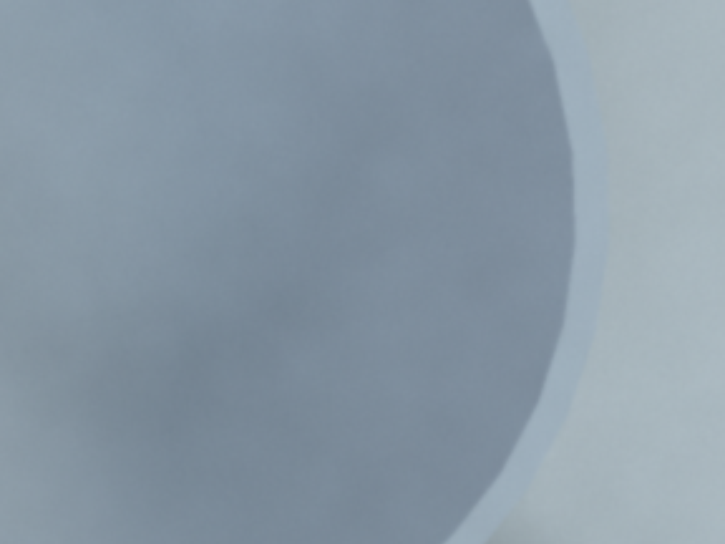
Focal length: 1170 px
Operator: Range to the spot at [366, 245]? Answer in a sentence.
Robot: The depth is 124 mm.
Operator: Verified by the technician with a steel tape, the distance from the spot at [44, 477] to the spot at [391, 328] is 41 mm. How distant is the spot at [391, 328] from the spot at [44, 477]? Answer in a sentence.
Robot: I get 41 mm.
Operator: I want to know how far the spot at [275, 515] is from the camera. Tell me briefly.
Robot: 126 mm from the camera.
